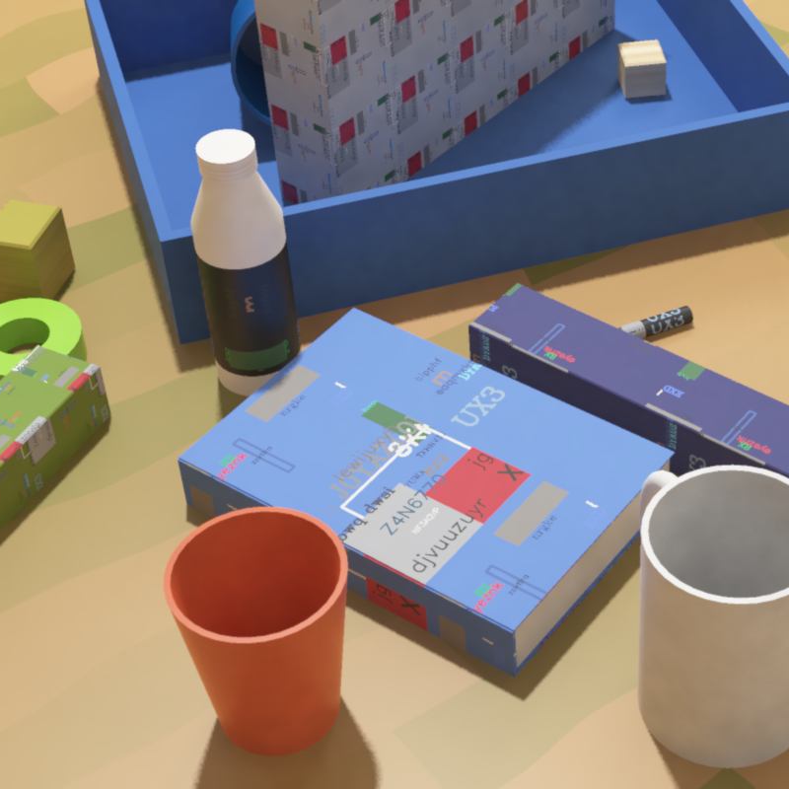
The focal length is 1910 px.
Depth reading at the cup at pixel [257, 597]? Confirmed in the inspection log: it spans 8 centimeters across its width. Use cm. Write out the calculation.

Physical size = 8.0 cm (as stated)
Opposite edges: (178, 626), (343, 635)
Size in pixels = sqrt((343 - 178)^2 + (635 - 626)^2) = 165 px
Distance = focal length * physical size / size in pixels = 1910 * 8.0 / 165 = 92.6 cm
